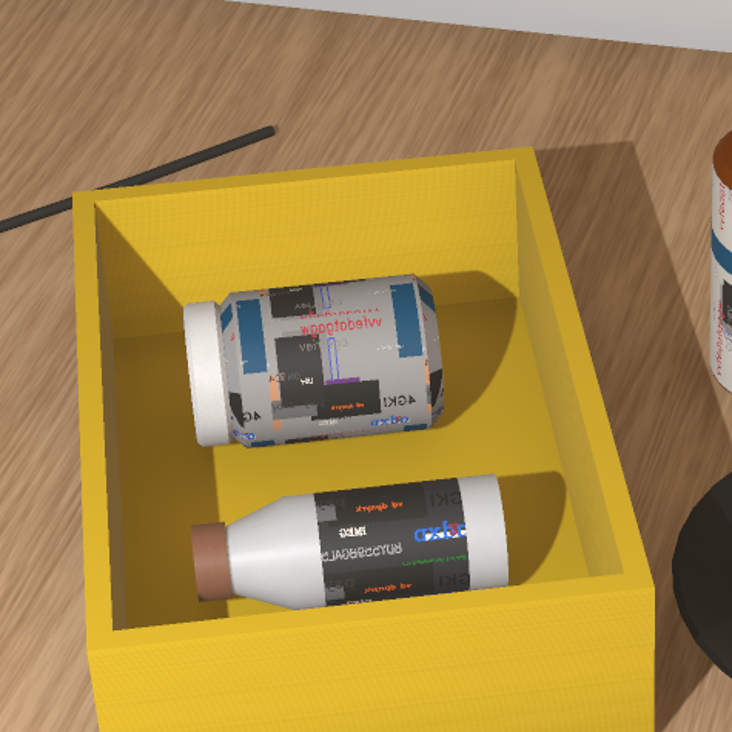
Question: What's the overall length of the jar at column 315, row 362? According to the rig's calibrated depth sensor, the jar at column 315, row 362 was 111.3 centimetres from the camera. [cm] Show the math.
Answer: Distance = 111.3 cm (given)
Edges: (190, 375), (440, 349)
Span in pixels = √((440 − 190)² + (375 − 349)²) = 251 px
Focal length ≈ 2860 px
True span = distance × span in pixels / focal length = 111.3 × 251 / 2860 = 9.8 cm
